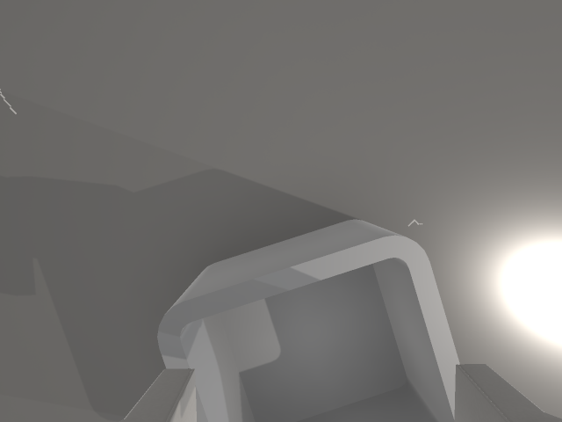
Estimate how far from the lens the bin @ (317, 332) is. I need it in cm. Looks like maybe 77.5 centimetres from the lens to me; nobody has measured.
19.4 cm

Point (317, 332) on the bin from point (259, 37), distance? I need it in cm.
14.3 cm

